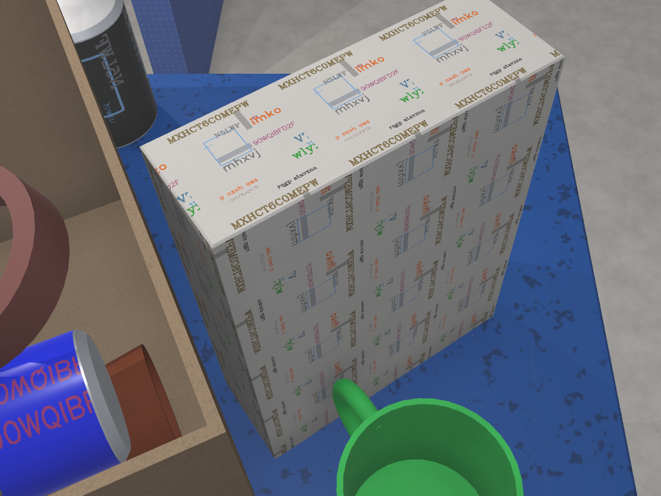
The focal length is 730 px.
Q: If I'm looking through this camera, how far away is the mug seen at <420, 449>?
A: About 15.9 inches.
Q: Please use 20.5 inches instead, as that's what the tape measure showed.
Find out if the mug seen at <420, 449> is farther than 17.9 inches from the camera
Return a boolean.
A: True
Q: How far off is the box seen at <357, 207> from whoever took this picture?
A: About 14.6 inches.
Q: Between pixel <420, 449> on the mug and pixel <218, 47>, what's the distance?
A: About 87 inches.
